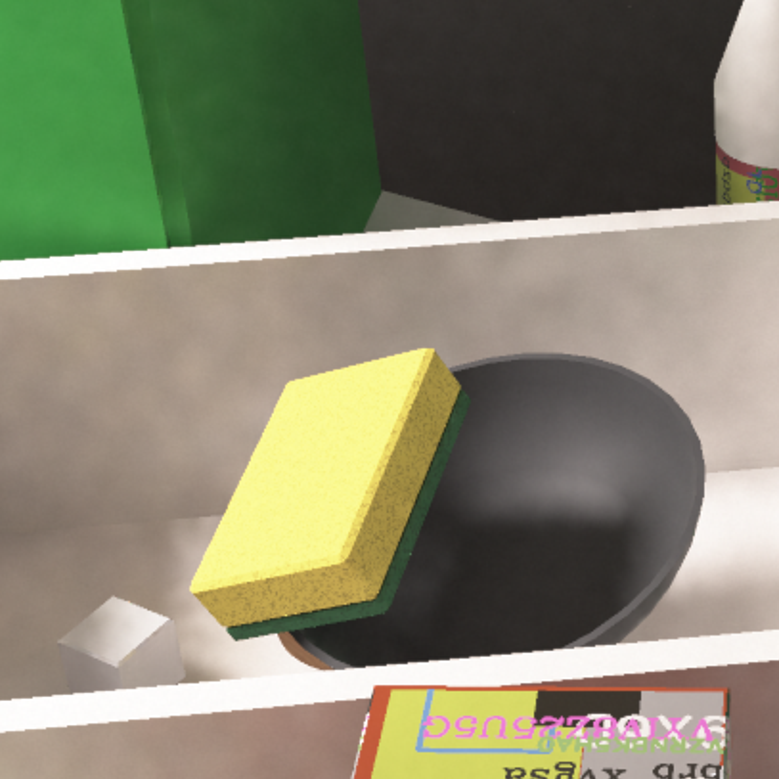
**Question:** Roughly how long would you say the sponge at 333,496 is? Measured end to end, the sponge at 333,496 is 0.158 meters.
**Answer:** 0.158 meters.

